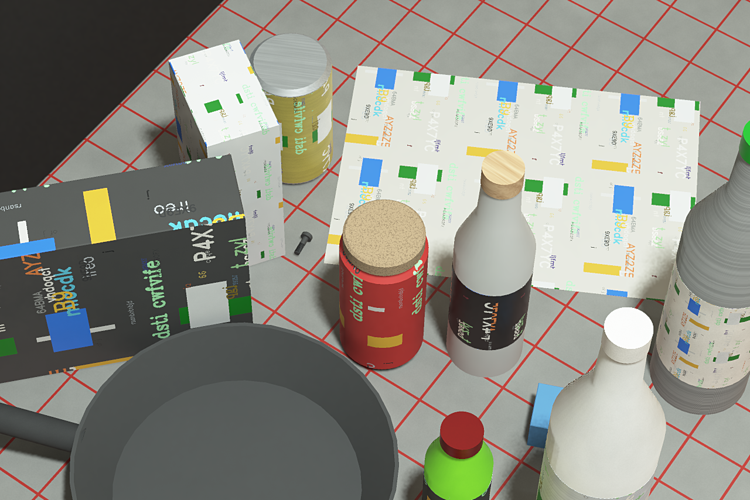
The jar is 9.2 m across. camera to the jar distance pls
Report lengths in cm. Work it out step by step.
9.2 m can't be right, so I'll go by the picture.
Actual size ≈ 6.4 cm
Edges: (339, 284), (426, 284)
Size in pixels = 426 - 339 = 87 px
Focal length ≈ 1960 px
Depth = focal length × actual size / size in pixels = 1960 × 6.4 / 87 = 144.2 cm
